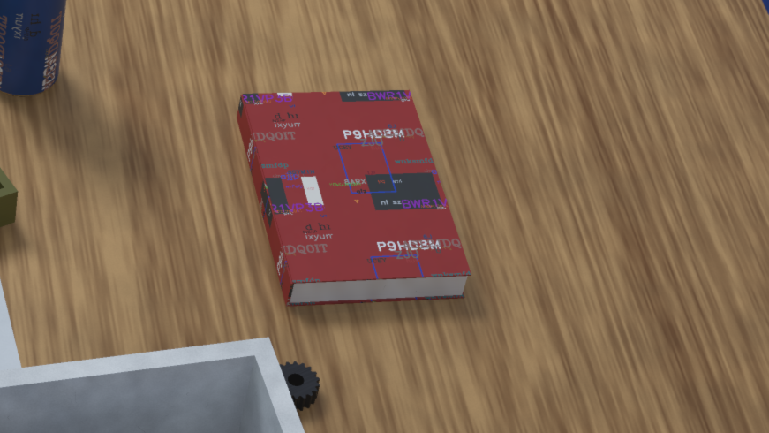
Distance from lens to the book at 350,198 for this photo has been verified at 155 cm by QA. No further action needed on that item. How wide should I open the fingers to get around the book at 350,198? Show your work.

Distance from the camera: about 155.0 cm (given)
Opposite edges: (263, 219), (437, 173)
Apparent size = sqrt((437 - 263)^2 + (219 - 173)^2) = 180 px
Focal length: about 2330 px
True size = distance from the camera * apparent size / focal length = 155.0 * 180 / 2330 = 12.0 cm
